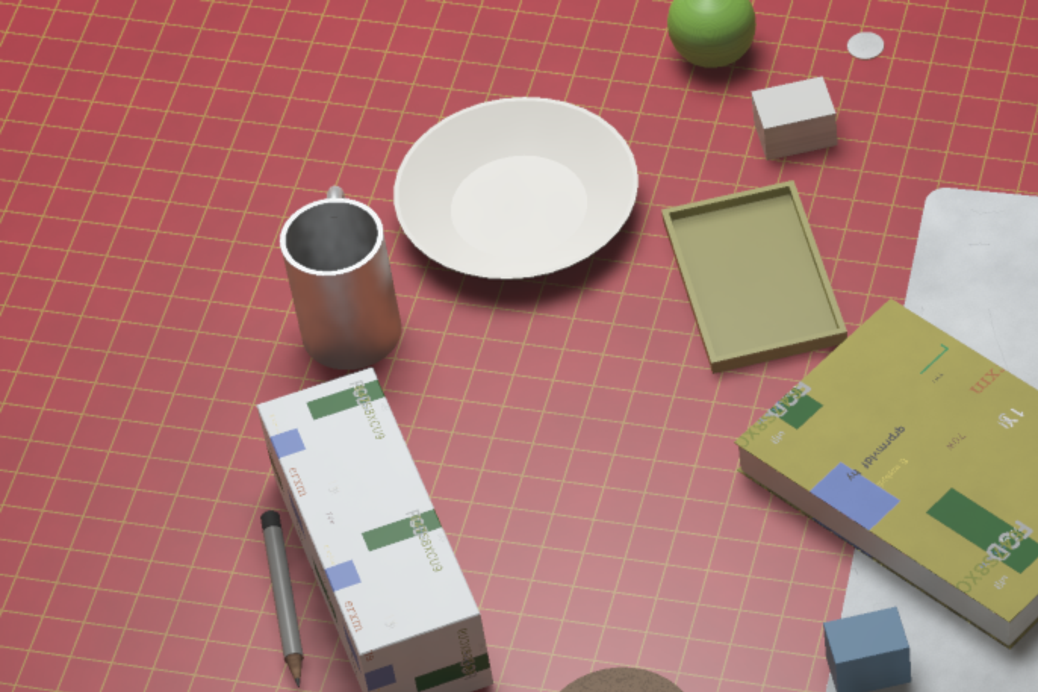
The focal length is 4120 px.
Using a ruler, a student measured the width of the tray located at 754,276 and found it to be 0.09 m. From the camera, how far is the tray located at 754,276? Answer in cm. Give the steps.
Real size ≈ 9.0 cm (from the question)
Edge pixels: (687, 297), (820, 254)
Apparent size = √((820 - 687)² + (297 - 254)²) = 140 px
Depth = focal length · real size / apparent size = 4120 · 9.0 / 140 = 264.9 cm
